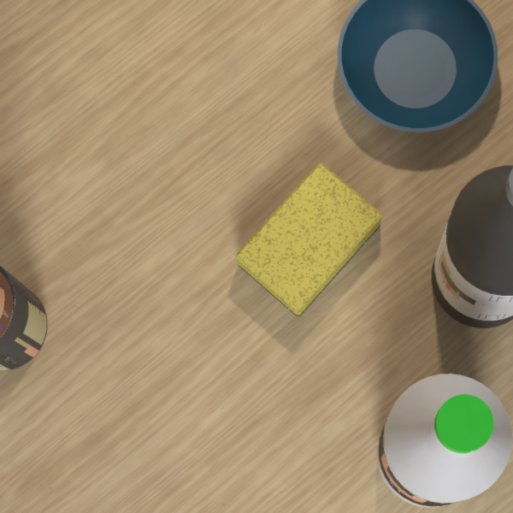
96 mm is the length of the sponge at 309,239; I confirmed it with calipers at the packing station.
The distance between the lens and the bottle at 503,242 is 883 mm.
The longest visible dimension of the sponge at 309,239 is 96 mm.
